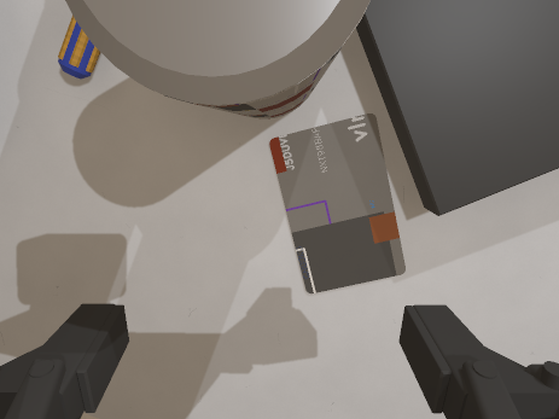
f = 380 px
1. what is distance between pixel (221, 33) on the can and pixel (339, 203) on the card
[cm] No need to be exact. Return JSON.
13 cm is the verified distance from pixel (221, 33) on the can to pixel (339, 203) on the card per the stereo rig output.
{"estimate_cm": 13}
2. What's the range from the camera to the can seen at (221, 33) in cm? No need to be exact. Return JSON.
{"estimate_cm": 5}
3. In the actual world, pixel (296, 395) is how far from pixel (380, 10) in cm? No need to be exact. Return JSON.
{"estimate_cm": 18}
